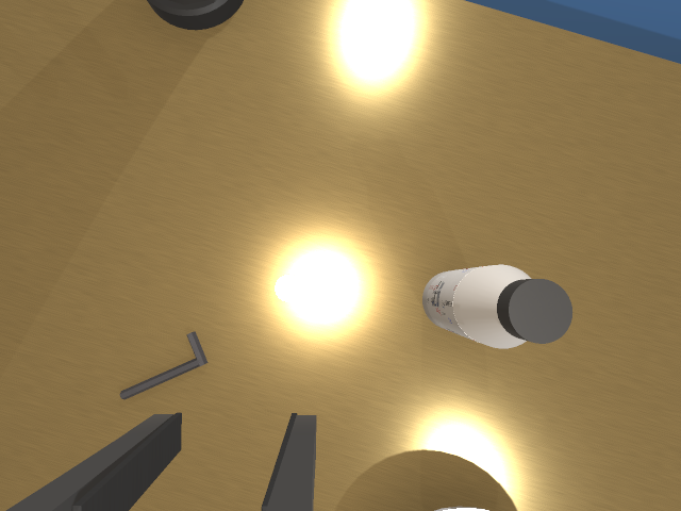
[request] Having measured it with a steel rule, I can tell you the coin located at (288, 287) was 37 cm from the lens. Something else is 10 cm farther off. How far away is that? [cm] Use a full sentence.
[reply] That comes to 47 cm.
